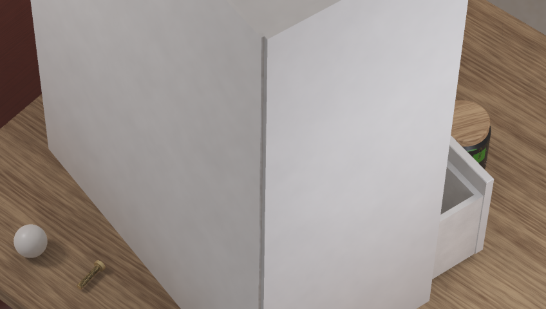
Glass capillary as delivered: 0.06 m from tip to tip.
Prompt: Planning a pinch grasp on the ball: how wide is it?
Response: 0.04 m

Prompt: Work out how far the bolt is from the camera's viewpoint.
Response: 2.56 m

